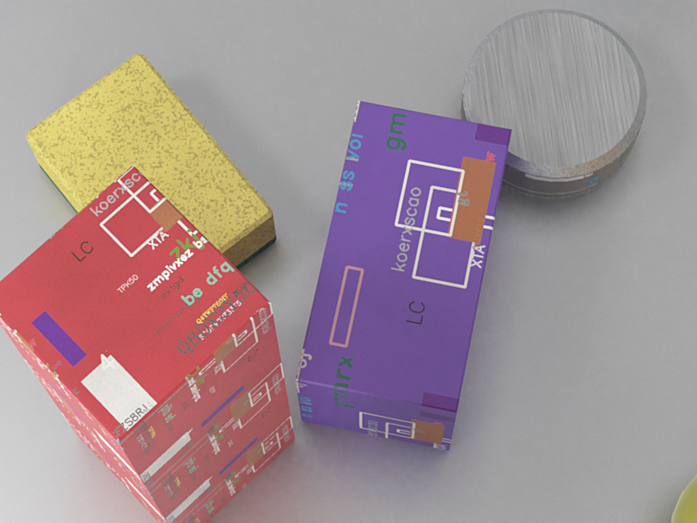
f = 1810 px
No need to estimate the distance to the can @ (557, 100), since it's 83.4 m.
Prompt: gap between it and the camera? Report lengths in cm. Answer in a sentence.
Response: It looks closer to 83.4 centimeters, so I'd double-check that 83.4 m.

